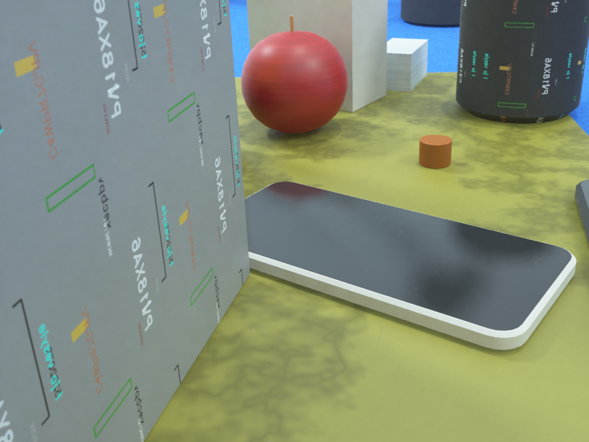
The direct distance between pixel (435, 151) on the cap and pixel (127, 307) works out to 24.6 centimetres.
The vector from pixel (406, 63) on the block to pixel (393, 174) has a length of 17.2 centimetres.
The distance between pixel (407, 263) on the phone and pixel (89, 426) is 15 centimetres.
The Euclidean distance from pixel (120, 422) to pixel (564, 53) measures 36.4 centimetres.
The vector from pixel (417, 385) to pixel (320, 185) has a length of 17.3 centimetres.
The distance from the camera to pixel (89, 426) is 18.2 centimetres.
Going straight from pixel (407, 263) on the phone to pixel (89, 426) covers 15 centimetres.
